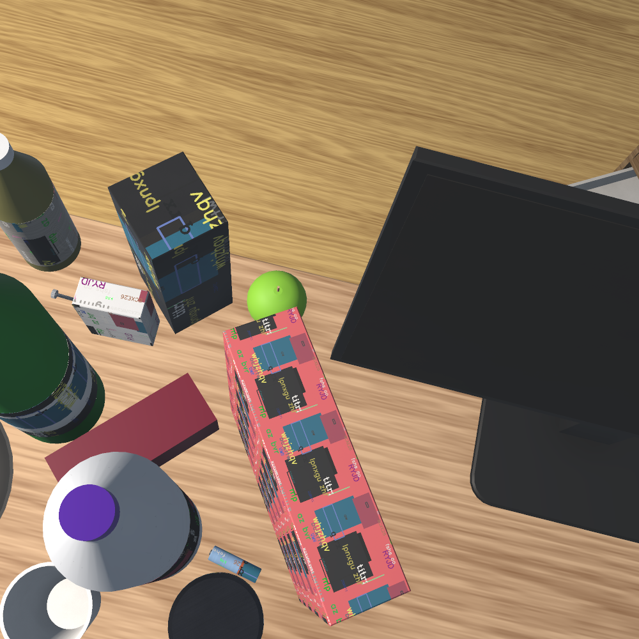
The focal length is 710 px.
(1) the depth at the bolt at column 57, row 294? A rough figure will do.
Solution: 29 inches
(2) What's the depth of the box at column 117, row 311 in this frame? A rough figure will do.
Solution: 26 inches
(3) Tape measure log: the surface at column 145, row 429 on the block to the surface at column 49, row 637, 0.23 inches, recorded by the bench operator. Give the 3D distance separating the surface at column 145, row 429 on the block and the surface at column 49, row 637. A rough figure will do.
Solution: That 0.23 inches doesn't fit this picture. I'd estimate 8 inches.
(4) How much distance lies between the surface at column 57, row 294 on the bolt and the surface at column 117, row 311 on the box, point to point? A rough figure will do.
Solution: 5 inches
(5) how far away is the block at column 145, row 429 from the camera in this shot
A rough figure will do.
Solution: 26 inches
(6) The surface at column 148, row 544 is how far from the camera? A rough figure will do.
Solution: 17 inches
